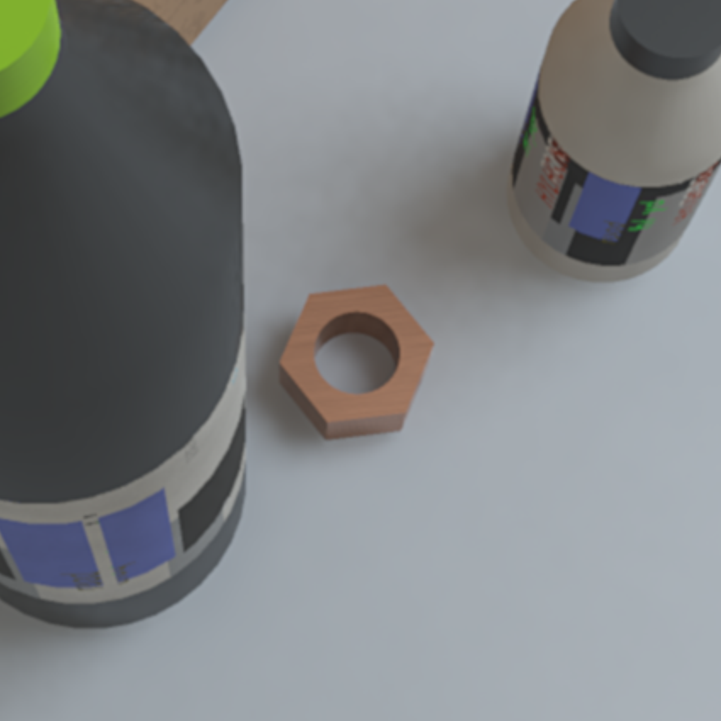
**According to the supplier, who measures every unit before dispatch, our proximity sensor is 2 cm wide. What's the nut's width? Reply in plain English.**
I'd estimate 4 cm.

